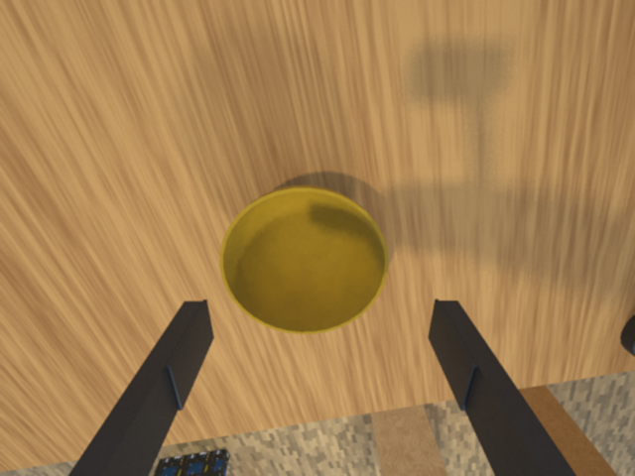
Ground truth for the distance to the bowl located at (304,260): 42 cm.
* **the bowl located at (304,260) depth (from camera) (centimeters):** 42
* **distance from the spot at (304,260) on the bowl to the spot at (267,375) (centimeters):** 23
